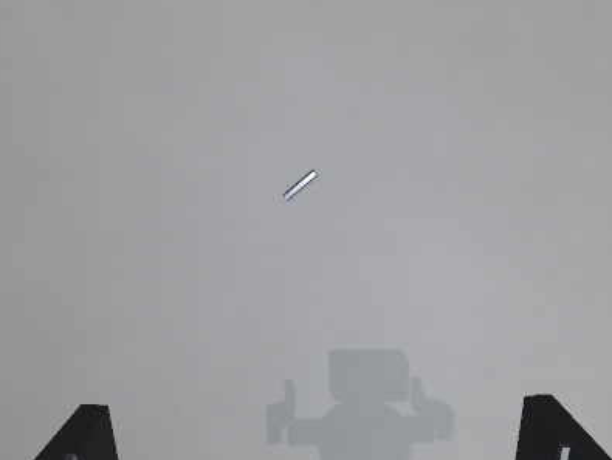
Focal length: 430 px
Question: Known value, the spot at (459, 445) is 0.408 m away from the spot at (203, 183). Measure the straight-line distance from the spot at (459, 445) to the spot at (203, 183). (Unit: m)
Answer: 0.408 m

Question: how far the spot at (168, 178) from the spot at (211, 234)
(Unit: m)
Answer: 0.066 m

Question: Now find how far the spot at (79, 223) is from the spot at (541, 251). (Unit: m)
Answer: 0.451 m

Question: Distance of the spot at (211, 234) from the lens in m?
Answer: 0.417 m

